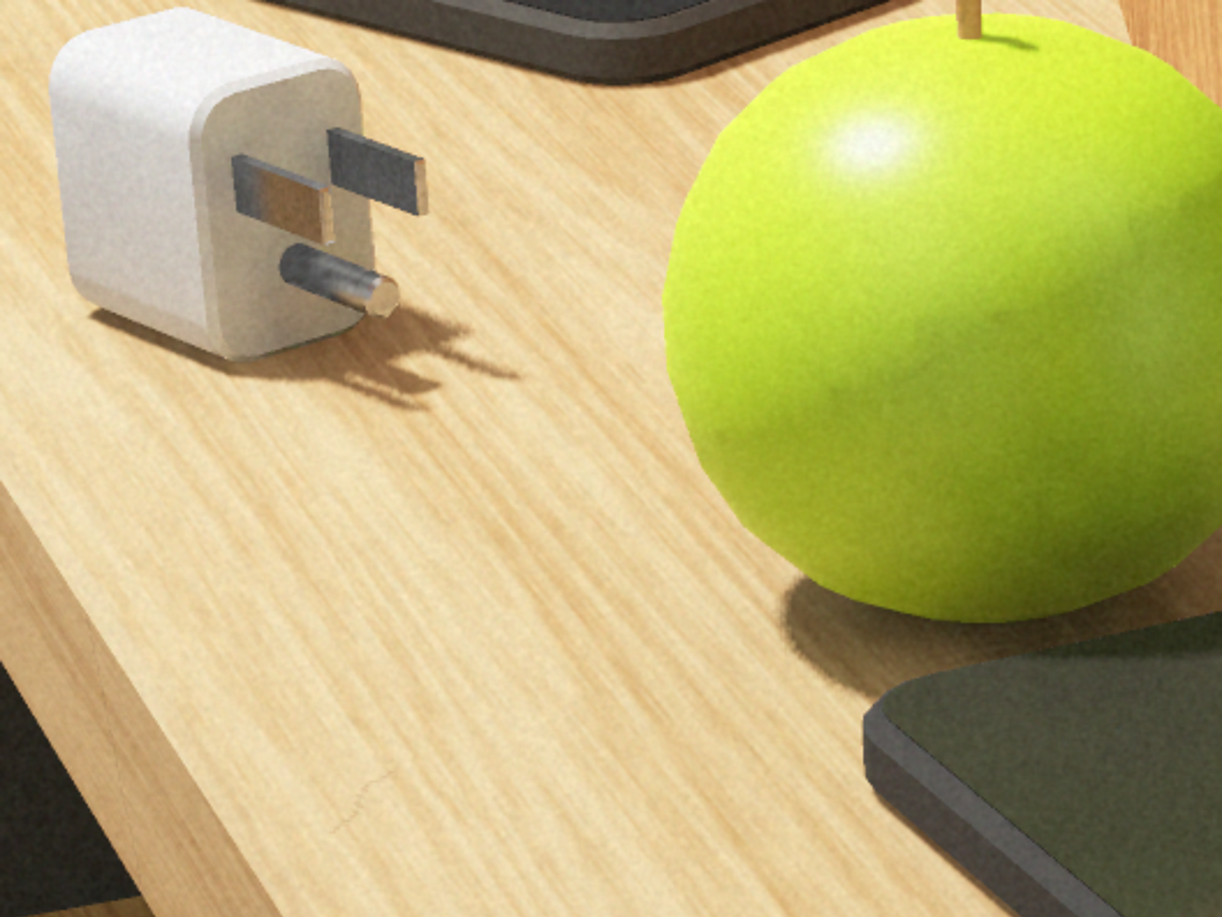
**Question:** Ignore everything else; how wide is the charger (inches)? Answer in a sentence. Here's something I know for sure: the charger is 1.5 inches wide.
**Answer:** The stated value is 1.5 inches.

